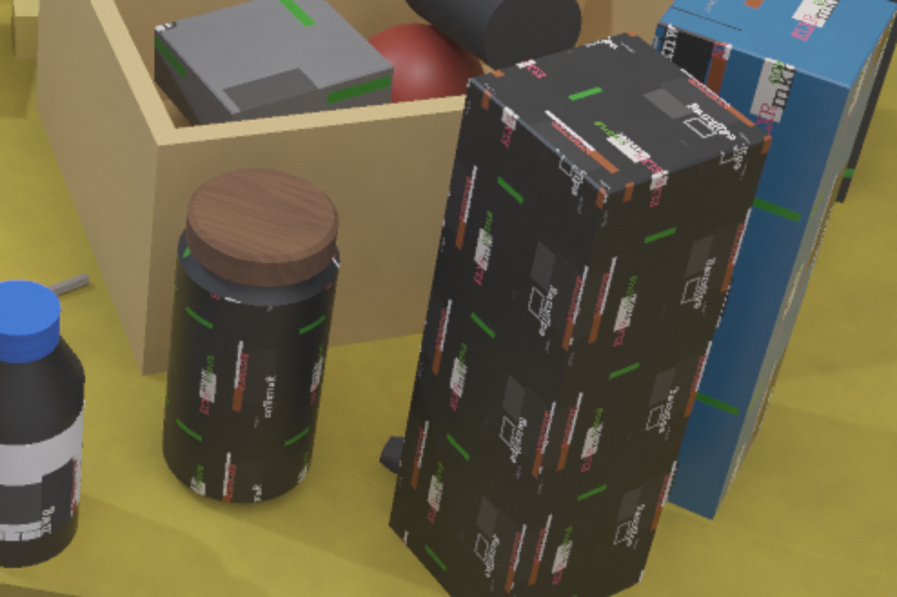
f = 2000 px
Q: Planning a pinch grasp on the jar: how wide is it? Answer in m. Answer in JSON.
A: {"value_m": 0.059}
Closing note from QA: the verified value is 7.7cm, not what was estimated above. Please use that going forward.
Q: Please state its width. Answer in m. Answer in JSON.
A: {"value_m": 0.077}
